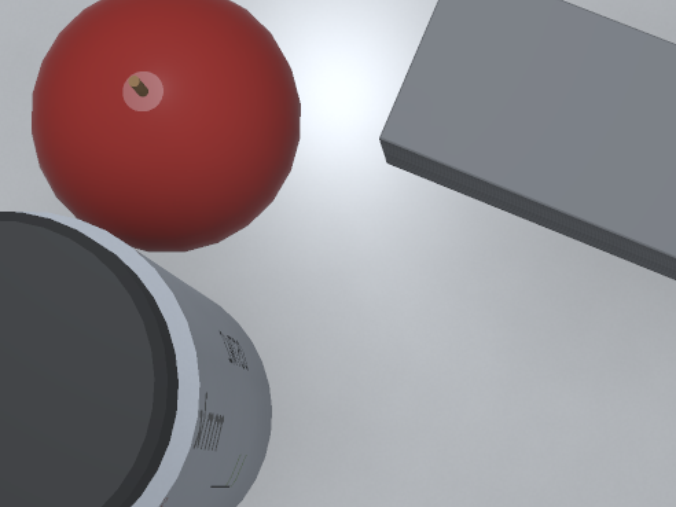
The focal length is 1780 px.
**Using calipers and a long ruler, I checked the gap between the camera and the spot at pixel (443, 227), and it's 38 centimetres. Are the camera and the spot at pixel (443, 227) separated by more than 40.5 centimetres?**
No

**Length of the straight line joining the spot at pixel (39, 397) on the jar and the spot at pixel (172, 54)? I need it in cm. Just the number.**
9.6

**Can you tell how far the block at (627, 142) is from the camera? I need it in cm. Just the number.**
35

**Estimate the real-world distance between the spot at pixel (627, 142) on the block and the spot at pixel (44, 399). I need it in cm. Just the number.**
13.9

